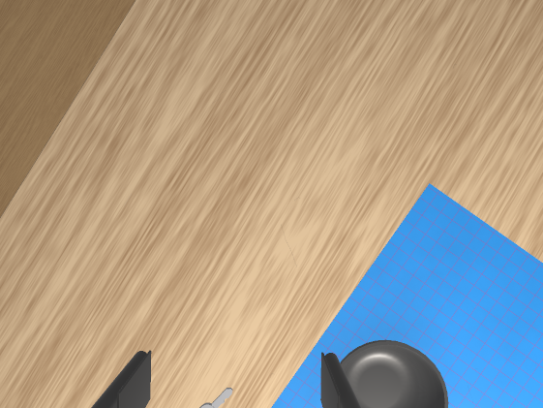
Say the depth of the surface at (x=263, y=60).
About 34cm.

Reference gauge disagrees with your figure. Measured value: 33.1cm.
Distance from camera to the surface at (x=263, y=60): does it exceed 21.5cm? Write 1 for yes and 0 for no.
1

